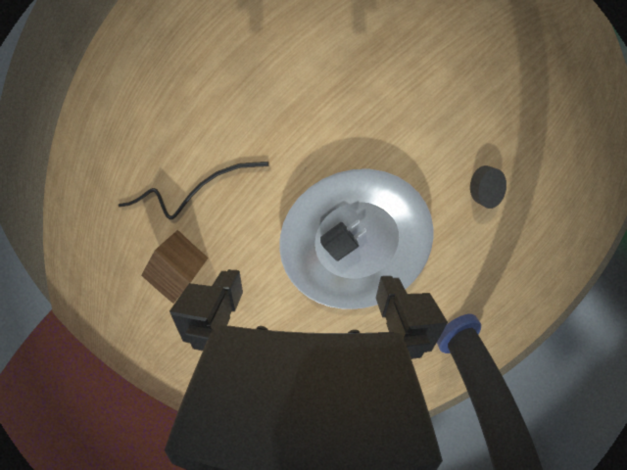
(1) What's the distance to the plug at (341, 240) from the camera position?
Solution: 22.8 cm
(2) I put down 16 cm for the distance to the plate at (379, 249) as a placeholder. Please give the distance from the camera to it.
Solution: 25.5 cm
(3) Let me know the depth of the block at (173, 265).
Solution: 21.2 cm
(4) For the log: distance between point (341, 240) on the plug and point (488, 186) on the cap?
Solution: 18.6 cm
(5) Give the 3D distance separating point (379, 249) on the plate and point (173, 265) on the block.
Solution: 23.1 cm
